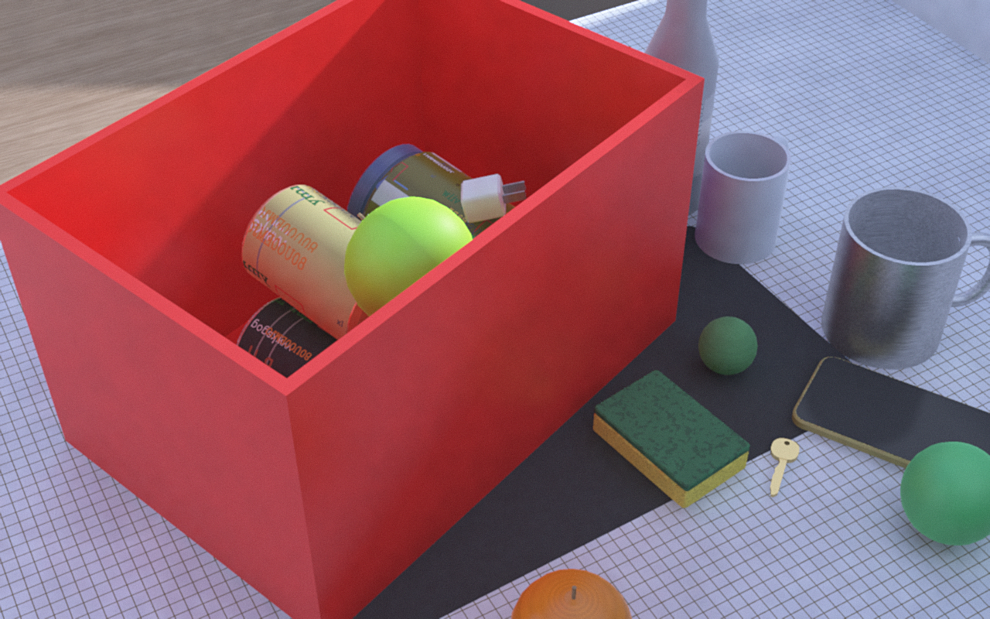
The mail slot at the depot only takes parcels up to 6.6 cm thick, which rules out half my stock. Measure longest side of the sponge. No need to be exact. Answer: Probably 10 cm.
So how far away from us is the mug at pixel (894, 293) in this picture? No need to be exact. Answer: About 95 cm.
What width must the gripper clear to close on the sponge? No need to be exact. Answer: That'd be about 6 cm.
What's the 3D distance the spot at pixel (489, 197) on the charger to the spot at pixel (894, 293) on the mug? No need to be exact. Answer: Just about 30 cm.
